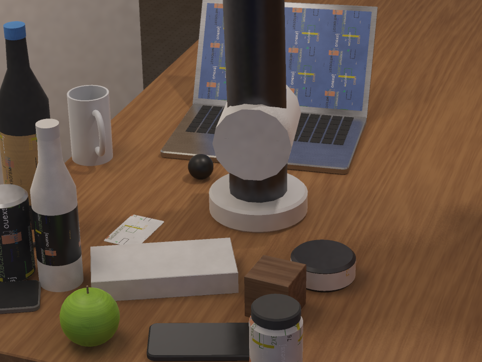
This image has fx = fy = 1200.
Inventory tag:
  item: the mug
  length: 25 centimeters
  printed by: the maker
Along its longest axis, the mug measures 25 centimeters.
